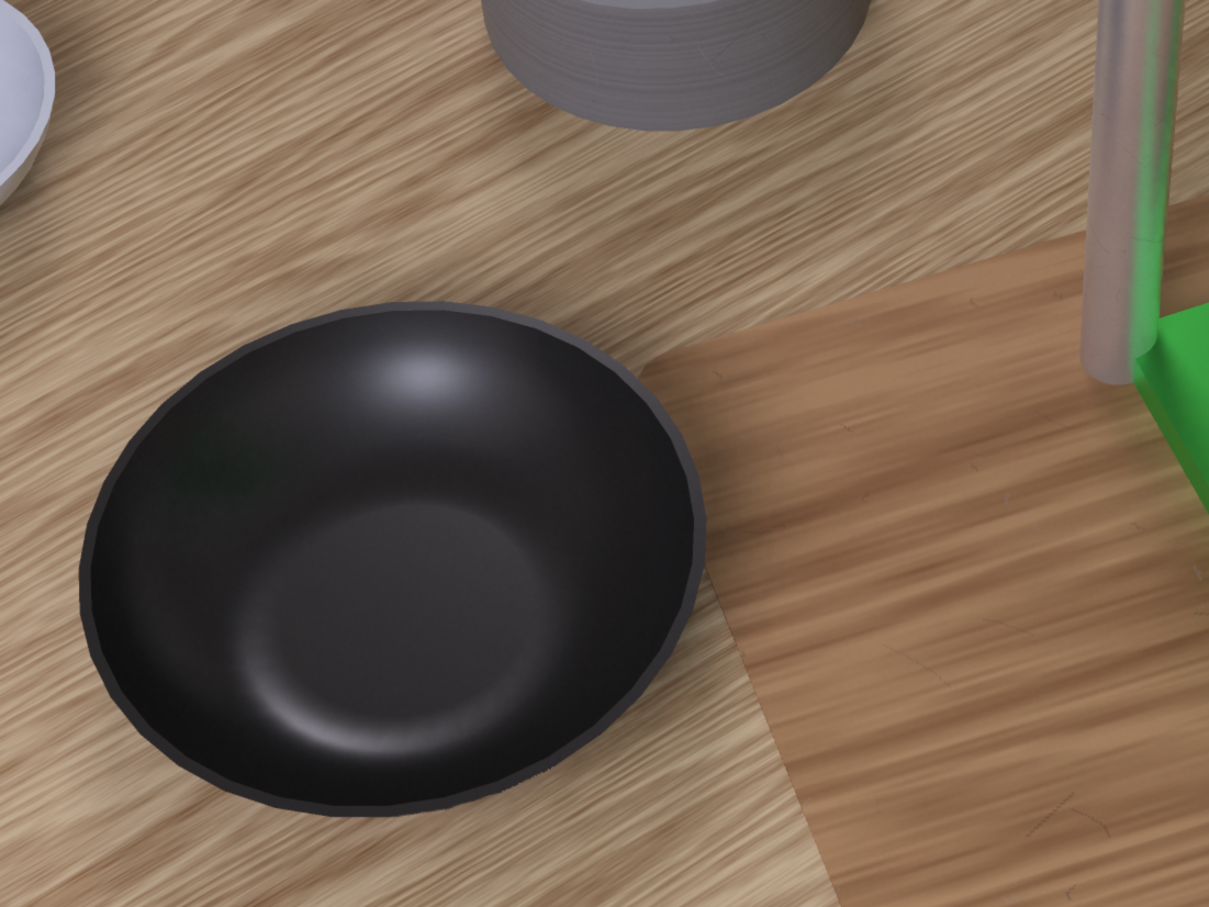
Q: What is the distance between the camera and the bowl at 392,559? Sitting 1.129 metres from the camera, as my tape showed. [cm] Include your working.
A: Distance: about 112.9 cm (from the question)
No estimate is needed, so the answer is 112.9 cm.
